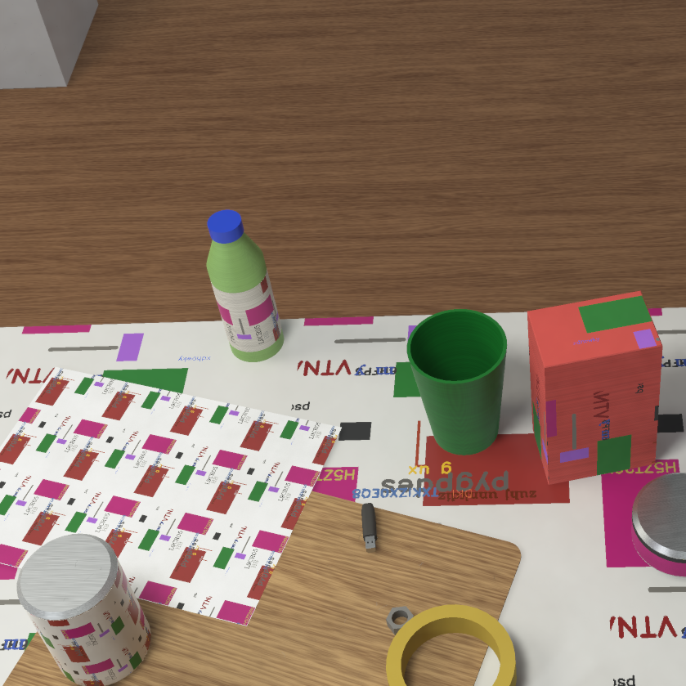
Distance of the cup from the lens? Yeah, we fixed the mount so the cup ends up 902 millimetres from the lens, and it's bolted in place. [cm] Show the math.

Distance from the camera = 90.2 cm (your figure)
No estimate is needed, so the answer is 90.2 cm.
